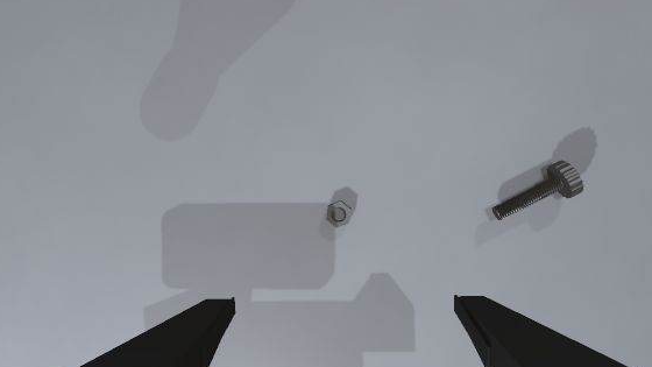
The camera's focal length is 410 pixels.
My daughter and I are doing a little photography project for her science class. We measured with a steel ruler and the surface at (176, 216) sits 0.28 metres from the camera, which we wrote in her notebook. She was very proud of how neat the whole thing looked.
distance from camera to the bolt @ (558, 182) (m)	0.248
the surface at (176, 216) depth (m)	0.28
